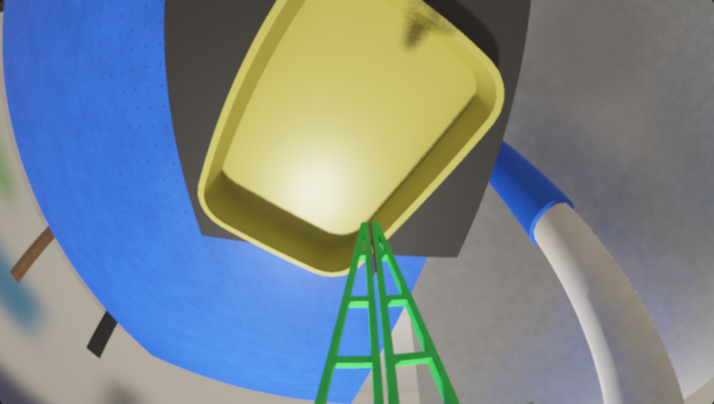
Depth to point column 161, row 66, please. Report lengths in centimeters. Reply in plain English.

Estimated at 21 centimetres.

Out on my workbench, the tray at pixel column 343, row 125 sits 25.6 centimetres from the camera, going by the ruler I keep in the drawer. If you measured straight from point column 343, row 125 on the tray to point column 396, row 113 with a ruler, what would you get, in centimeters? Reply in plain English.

5.6 centimetres

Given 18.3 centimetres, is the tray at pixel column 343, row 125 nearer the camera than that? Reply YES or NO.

NO

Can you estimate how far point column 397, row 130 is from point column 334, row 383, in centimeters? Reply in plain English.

Straight line: 88.2 centimetres.

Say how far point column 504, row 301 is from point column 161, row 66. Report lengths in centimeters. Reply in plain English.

It comes to 89.9 centimetres.

